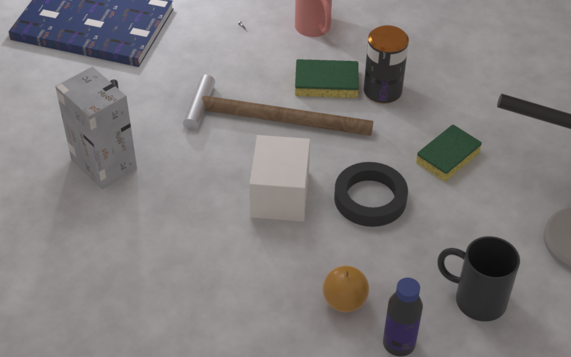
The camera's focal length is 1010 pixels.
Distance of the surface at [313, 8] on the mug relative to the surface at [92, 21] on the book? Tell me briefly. I get 0.4m.
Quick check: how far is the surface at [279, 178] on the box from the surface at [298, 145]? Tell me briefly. Approximately 0.07m.
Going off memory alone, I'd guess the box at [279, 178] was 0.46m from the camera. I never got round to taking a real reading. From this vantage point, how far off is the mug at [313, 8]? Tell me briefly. Its depth is about 1.78m.
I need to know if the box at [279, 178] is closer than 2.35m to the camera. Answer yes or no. yes
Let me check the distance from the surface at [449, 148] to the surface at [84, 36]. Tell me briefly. ~0.68m
